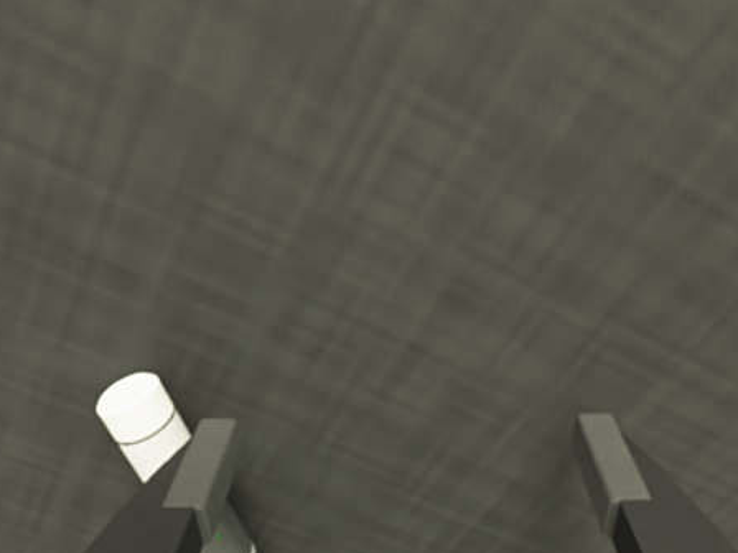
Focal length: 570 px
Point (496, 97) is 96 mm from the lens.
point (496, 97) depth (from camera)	96 mm.
